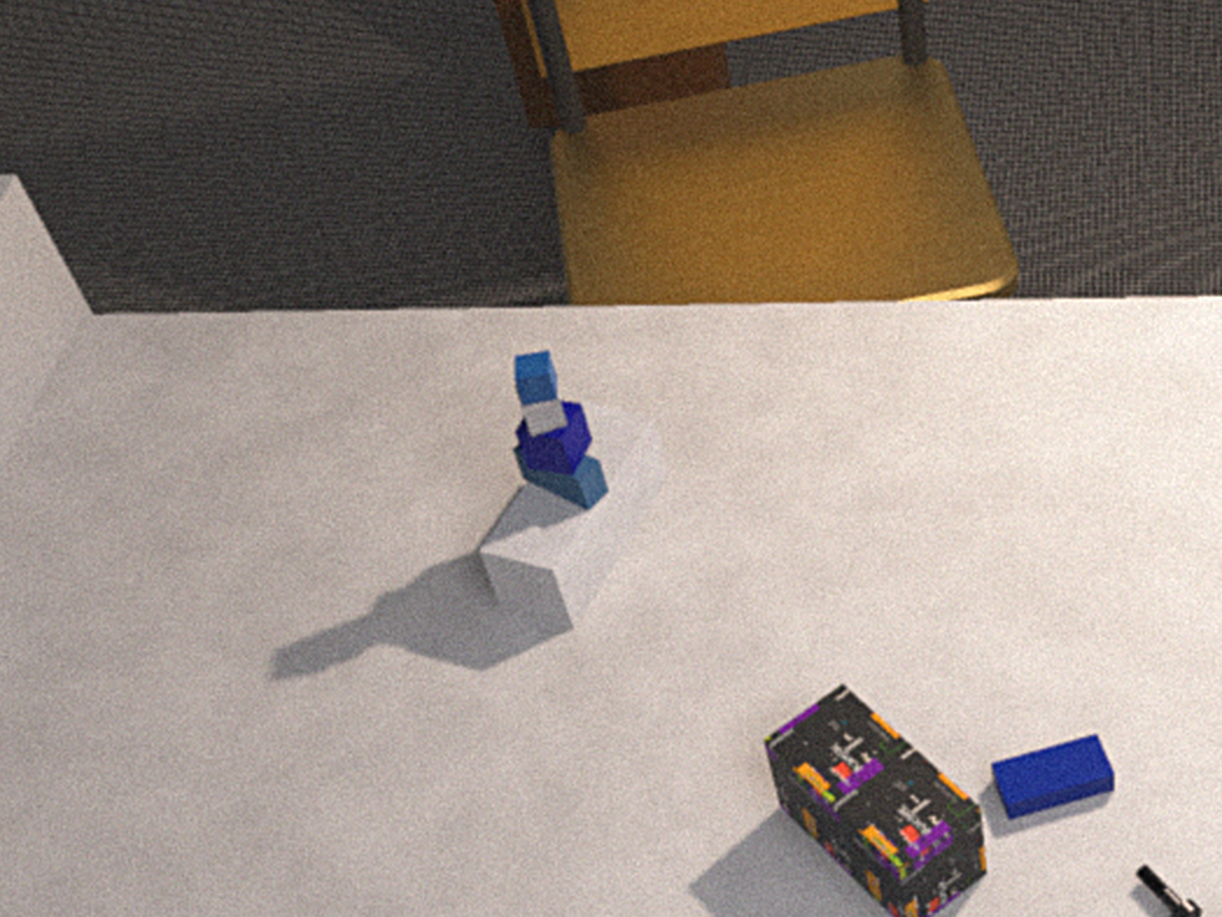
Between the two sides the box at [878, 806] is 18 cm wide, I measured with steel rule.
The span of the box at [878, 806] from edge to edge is 18 cm.
